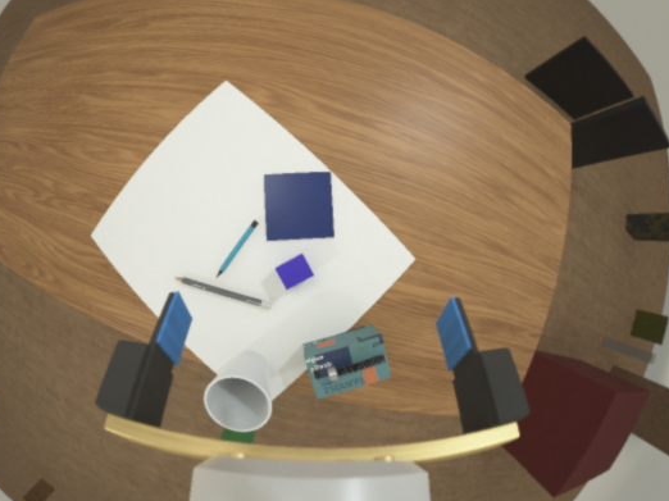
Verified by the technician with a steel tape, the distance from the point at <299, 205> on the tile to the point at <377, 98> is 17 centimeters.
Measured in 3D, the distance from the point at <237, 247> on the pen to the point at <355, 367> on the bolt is 17.5 centimeters.
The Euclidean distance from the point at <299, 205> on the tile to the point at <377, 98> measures 17 centimeters.
